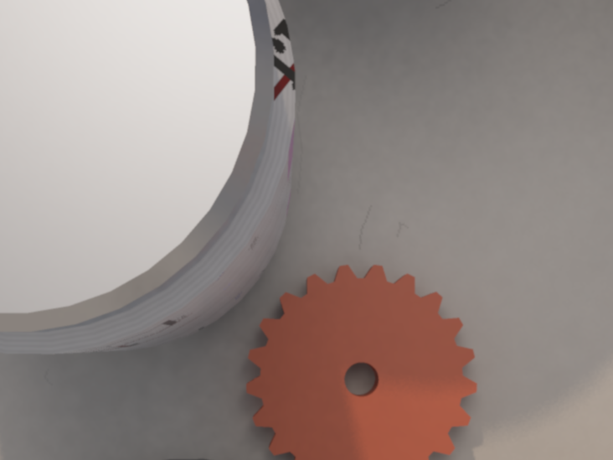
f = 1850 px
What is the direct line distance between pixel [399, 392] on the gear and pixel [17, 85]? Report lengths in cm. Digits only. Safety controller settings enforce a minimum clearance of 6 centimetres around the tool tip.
14.3

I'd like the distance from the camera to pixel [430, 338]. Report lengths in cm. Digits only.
32.7

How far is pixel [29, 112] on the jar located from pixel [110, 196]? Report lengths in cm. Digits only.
1.3

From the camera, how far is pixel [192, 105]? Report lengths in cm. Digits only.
19.9

